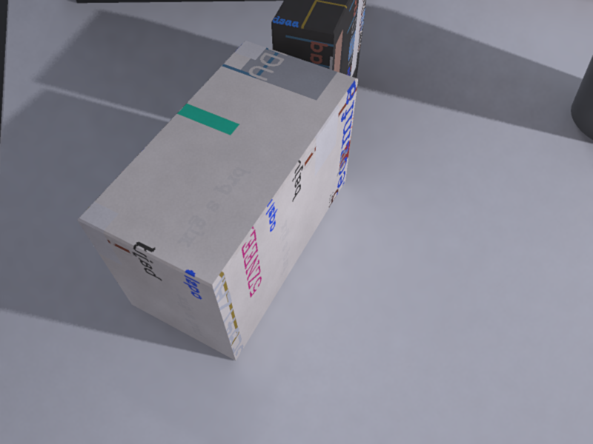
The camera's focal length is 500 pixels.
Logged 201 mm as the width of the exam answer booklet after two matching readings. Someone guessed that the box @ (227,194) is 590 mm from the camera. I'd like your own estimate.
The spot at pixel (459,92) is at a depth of 335 mm.
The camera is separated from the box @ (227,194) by 193 mm.
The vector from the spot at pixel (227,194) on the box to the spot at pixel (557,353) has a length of 170 mm.
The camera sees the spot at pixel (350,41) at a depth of 278 mm.
